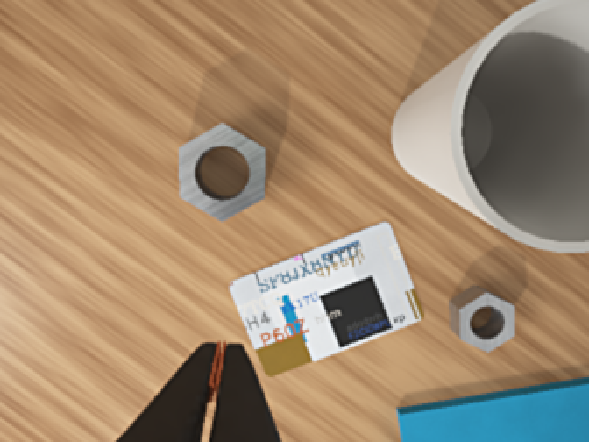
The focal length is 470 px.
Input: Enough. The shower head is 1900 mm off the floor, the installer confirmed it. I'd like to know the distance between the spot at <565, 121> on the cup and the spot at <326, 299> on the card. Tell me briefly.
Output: ~128 mm
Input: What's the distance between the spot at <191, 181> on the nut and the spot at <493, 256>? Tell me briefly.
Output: approx 153 mm
